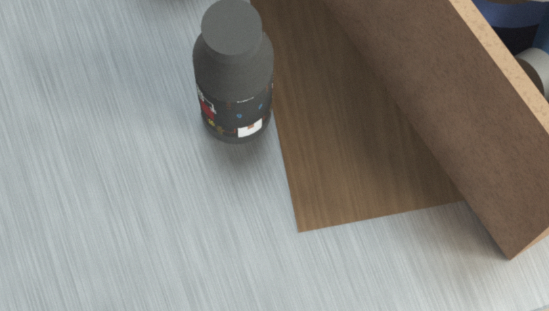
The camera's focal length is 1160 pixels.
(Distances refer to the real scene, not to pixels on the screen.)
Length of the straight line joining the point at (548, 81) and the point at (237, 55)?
approximately 16.5 centimetres
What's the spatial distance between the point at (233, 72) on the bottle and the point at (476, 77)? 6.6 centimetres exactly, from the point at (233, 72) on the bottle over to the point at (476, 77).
6.6 centimetres
